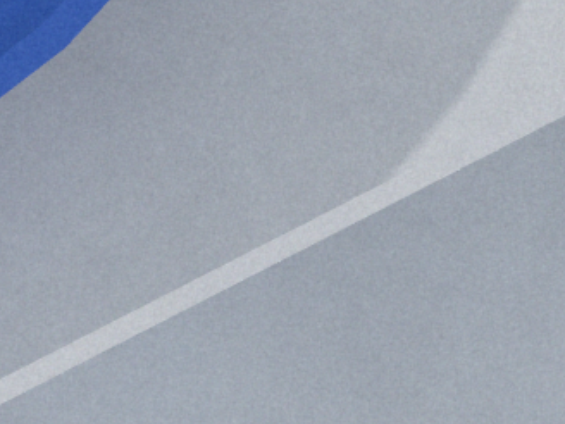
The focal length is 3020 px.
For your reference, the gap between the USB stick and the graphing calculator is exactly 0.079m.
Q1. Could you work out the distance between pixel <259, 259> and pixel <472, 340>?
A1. 0.264m

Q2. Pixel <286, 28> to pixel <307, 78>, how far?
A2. 0.005m

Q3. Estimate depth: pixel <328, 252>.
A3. 0.554m

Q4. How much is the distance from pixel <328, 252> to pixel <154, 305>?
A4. 0.269m

